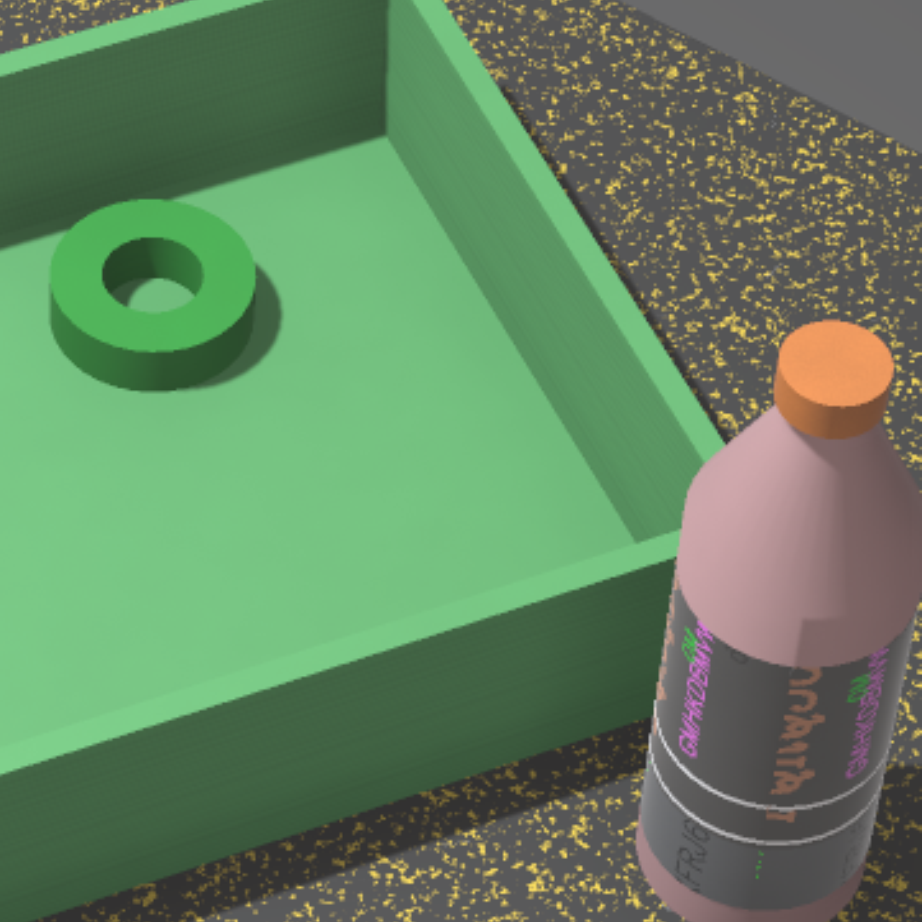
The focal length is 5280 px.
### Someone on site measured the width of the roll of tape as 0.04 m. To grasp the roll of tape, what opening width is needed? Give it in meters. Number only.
0.04

